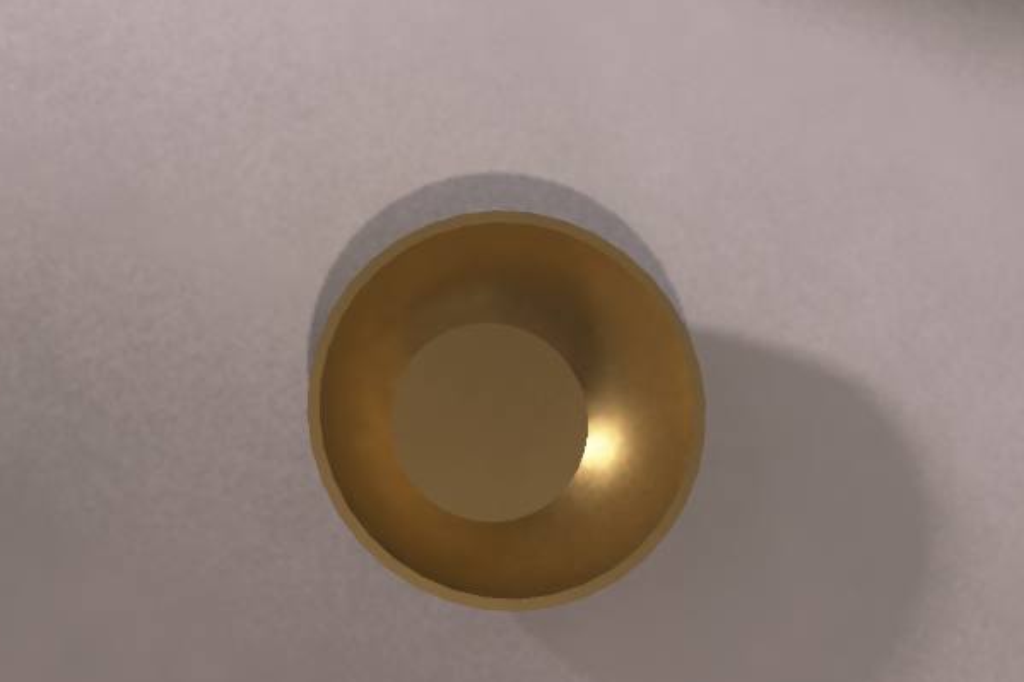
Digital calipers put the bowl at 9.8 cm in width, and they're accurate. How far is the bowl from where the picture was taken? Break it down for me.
Real span = 9.8 cm, as given
Edge pixels: (308, 411), (705, 411)
Span in pixels = 705 − 308 = 397 px
Focal length ≈ 2540 px
Distance = focal length × real span / span in pixels = 2540 × 9.8 / 397 = 62.7 cm
